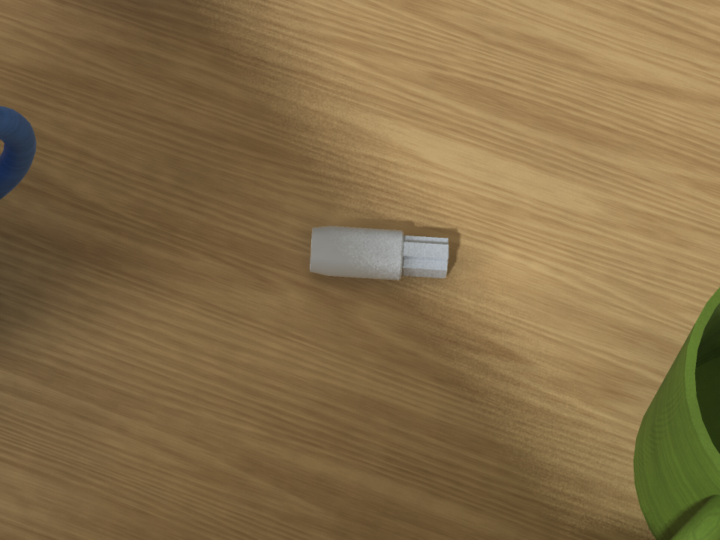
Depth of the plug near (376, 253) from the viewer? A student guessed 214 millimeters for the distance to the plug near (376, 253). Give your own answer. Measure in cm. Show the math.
Physical size ≈ 4.5 cm
Edges: (310, 249), (448, 258)
Apparent size = √((448 − 310)² + (258 − 249)²) = 138 px
Focal length ≈ 2140 px
Depth = focal length × physical size ÷ apparent size = 2140 × 4.5 ÷ 138 = 69.8 cm
